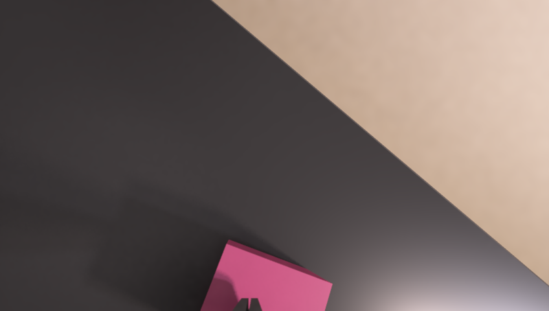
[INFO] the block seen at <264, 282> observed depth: 12.3 cm
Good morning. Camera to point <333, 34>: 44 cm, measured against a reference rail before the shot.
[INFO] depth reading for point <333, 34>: 44 cm
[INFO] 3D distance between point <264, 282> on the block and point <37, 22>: 20.1 cm
